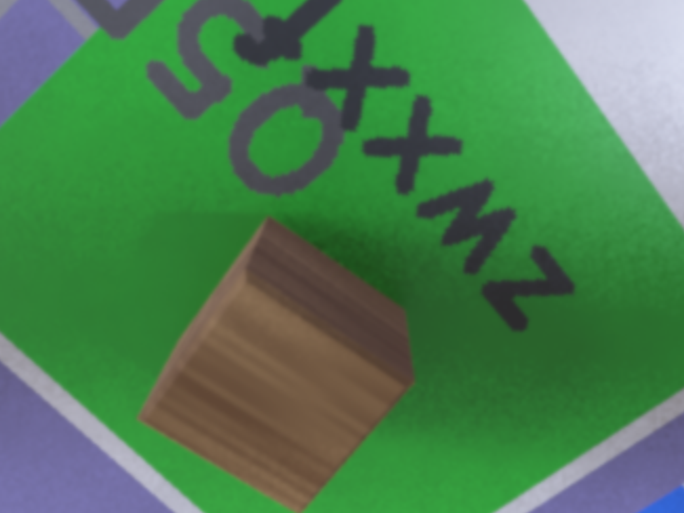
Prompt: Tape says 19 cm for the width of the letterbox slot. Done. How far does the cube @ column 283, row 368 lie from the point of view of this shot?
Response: 15.1 cm.

